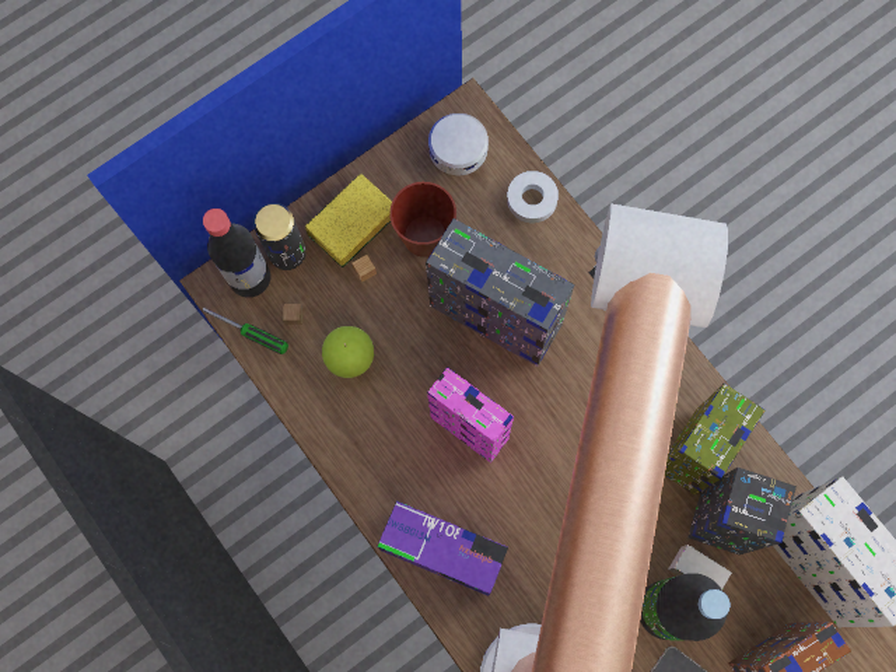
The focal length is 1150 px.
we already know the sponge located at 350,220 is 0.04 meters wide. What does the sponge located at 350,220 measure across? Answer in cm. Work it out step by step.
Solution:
Physical span ≈ 4.0 cm (as stated)
So the width is 4.0 cm.
